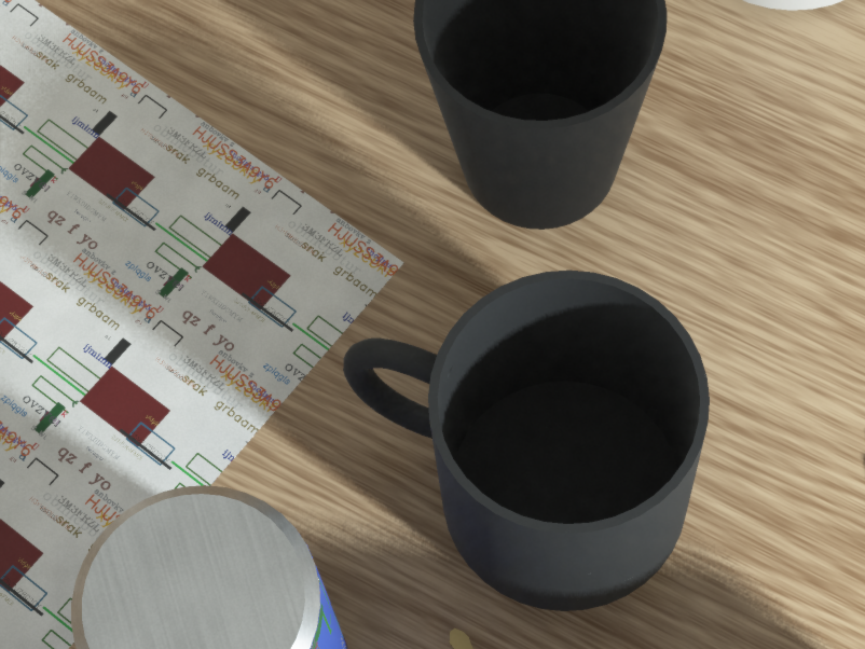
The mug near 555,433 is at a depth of 69 centimetres.
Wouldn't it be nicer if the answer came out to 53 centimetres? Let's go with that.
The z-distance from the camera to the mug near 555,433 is 69 centimetres.
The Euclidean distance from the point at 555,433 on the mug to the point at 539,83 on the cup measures 14 centimetres.
